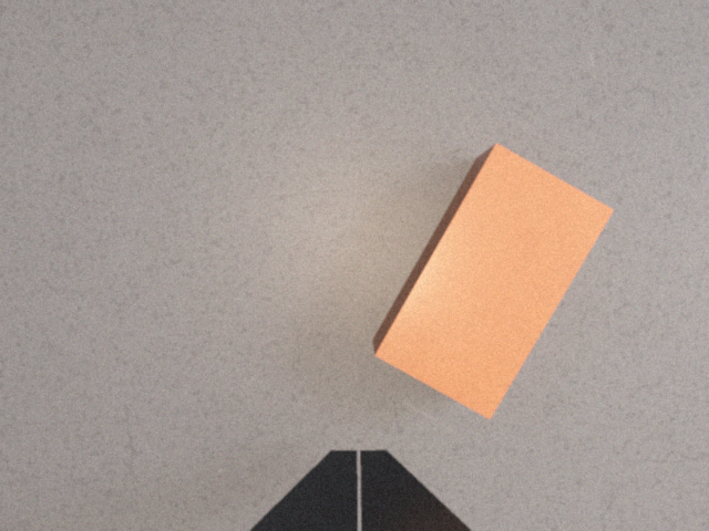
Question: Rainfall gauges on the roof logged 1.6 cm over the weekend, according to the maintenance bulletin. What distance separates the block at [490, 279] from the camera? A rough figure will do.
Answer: 9 cm

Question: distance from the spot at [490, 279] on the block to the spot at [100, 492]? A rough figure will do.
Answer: 11 cm

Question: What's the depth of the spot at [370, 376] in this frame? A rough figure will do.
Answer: 10 cm

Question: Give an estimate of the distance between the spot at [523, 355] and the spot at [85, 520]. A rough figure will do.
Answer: 11 cm

